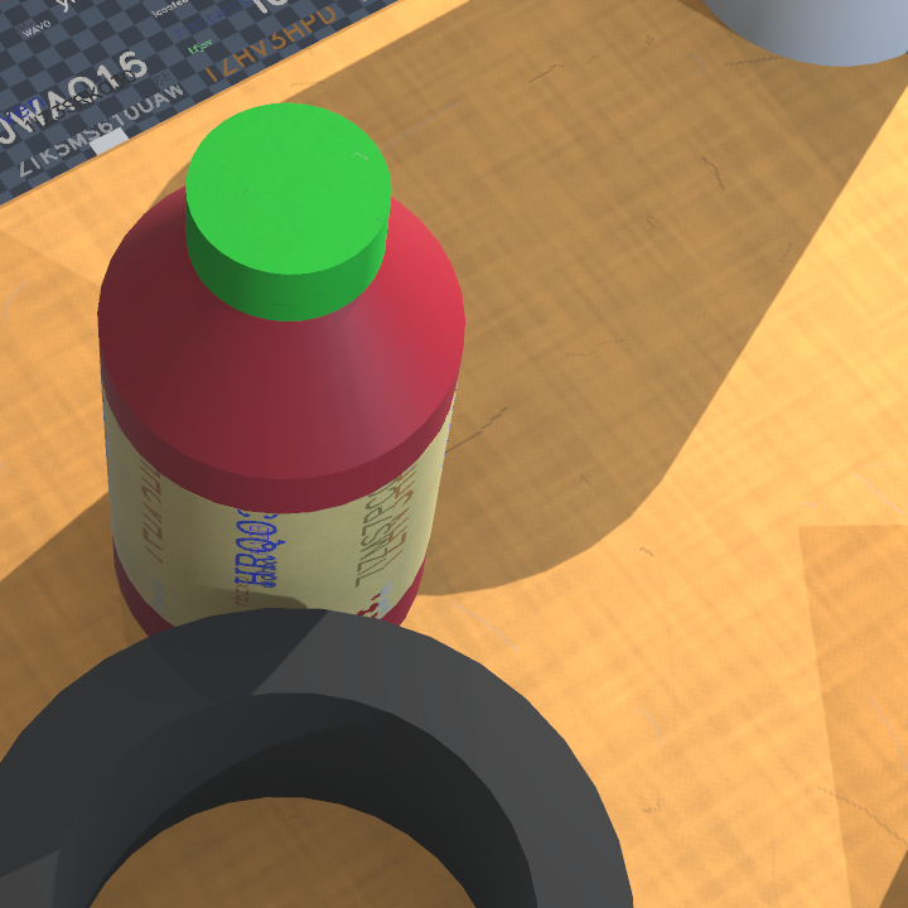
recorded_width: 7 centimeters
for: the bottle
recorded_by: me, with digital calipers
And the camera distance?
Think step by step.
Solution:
Actual size = 7.0 cm (your figure)
Endpoints: (101, 374), (460, 358)
Size in the image = √((460 - 101)² + (374 - 358)²) = 359 px
Focal length ≈ 2550 px
Distance = focal length × actual size / size in the image = 2550 × 7.0 / 359 = 49.7 cm
